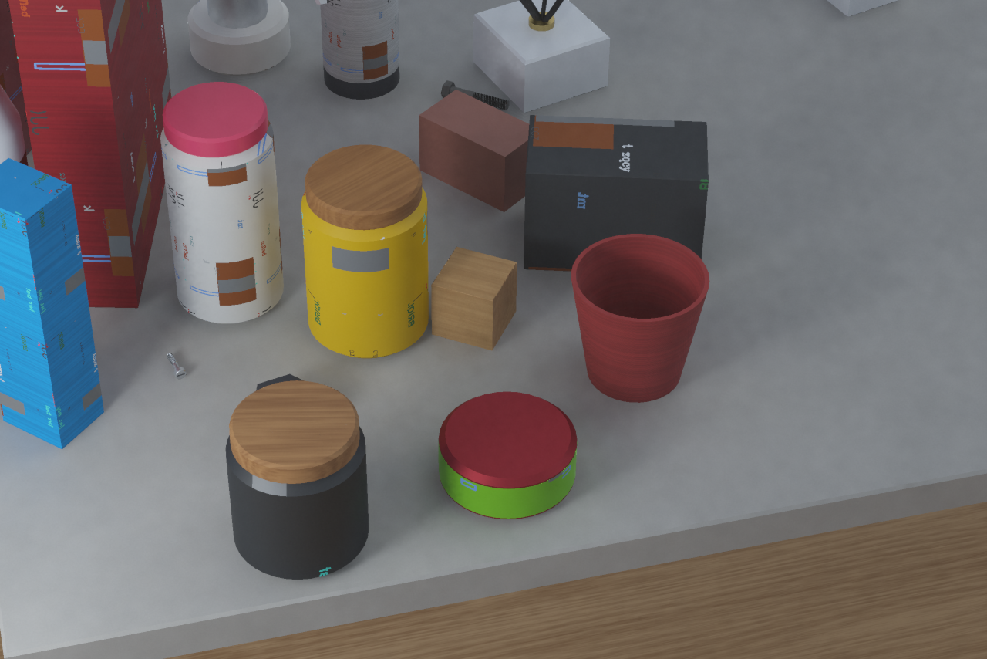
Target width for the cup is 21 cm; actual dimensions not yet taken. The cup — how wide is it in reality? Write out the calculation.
Depth ~ 139.7 cm
Endpoints: (574, 297), (693, 335)
Span in pixels = sqrt((693 - 574)**2 + (335 - 297)**2) = 125 px
Focal length ~ 2230 px
Physical span = depth * span in pixels / focal length = 139.7 * 125 / 2230 = 7.8 cm
